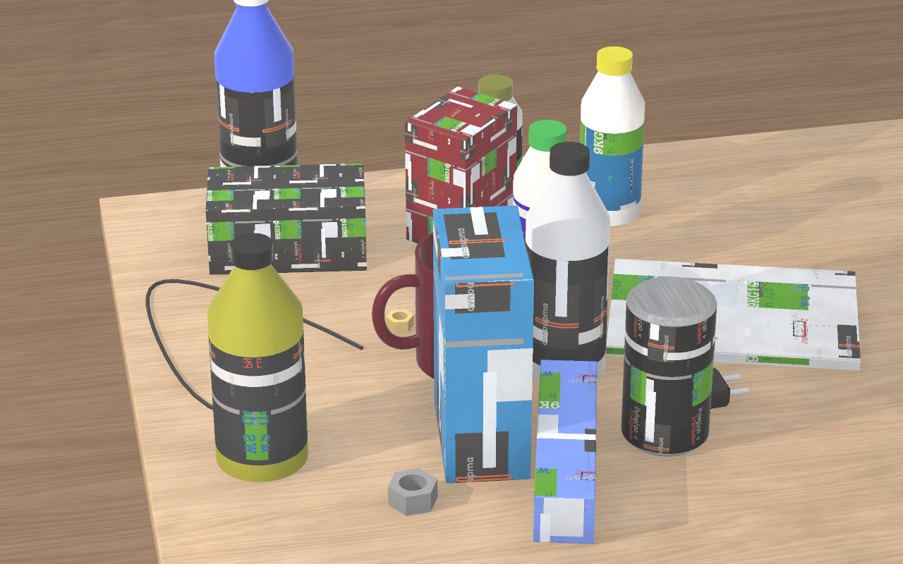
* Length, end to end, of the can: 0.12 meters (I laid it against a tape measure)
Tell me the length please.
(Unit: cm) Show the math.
Physical size = 12.0 cm (your figure)
There's nothing to calculate: the length is 12.0 cm.
